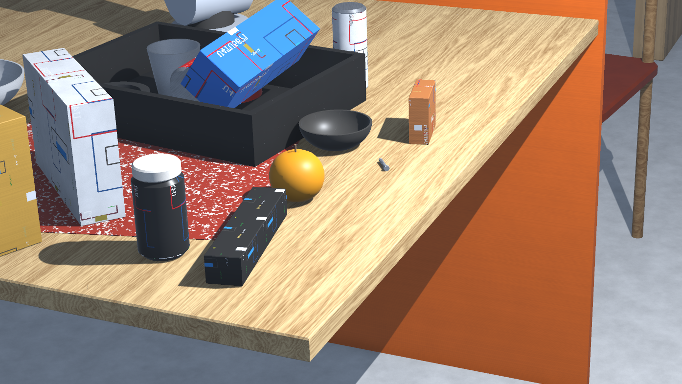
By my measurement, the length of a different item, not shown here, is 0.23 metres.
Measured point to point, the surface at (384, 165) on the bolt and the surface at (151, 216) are 0.39 metres apart.
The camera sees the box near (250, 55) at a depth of 1.92 metres.
